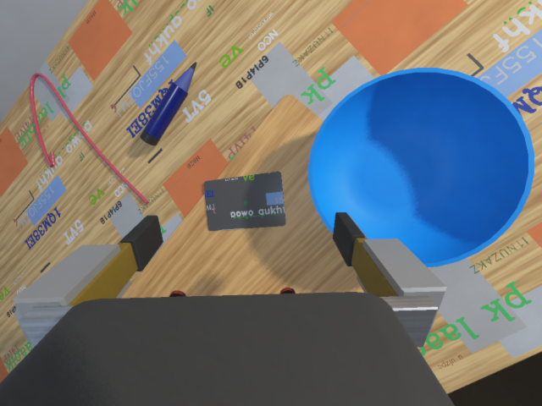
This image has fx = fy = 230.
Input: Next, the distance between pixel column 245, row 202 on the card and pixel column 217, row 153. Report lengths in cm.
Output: 6.2 centimetres
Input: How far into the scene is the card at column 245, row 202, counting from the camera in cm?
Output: 23.7 centimetres
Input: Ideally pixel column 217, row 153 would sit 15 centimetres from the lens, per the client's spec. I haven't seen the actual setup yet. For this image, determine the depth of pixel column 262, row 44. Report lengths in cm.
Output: 23 centimetres
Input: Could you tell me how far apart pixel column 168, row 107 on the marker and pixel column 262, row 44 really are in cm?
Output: 11.7 centimetres
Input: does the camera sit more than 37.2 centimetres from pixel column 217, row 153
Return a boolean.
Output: False
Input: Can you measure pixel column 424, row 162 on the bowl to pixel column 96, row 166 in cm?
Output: 36.2 centimetres
